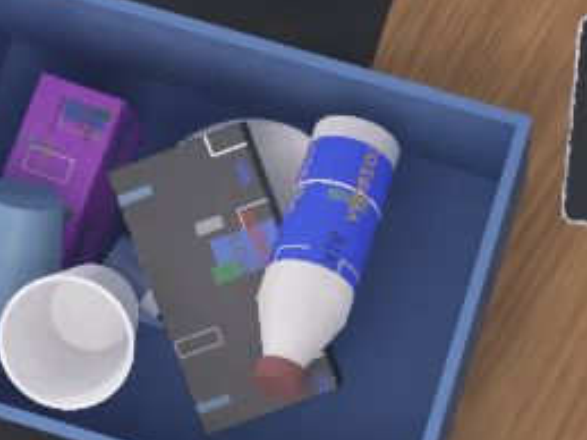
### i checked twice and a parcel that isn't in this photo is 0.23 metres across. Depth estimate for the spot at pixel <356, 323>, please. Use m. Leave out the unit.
1.57

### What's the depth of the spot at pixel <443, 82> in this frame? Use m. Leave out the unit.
1.59

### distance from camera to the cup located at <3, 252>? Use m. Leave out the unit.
1.41

